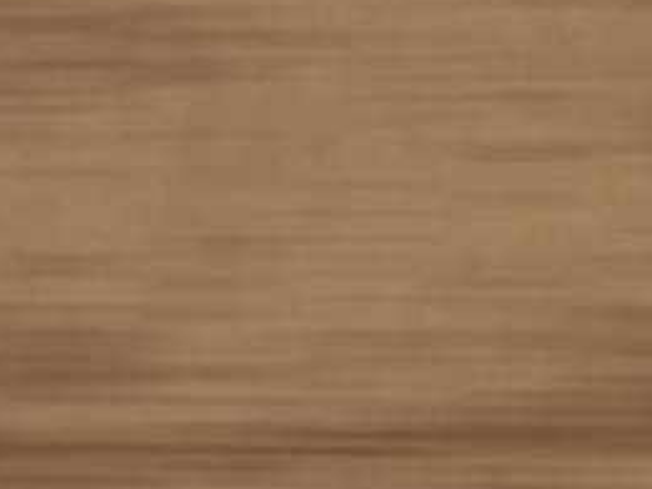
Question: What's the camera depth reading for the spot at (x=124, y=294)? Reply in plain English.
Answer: The depth of the spot at (x=124, y=294) is 265 millimeters.

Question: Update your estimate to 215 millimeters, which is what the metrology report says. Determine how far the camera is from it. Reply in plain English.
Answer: Along the camera's viewing axis, the spot at (x=124, y=294) is 215 millimeters out.

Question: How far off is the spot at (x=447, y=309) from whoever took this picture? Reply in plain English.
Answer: The distance between the lens and the spot at (x=447, y=309) is 213 millimeters.

